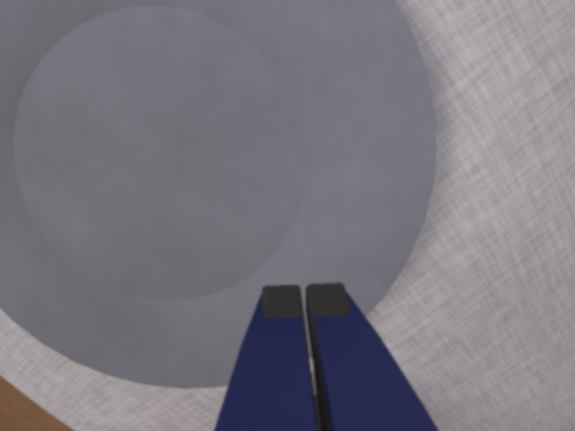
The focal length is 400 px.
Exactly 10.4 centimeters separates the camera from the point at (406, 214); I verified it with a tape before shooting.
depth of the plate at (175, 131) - 10 centimeters
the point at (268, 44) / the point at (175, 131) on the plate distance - 3.2 centimeters
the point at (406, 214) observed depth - 10.4 centimeters
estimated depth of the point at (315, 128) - 10 centimeters
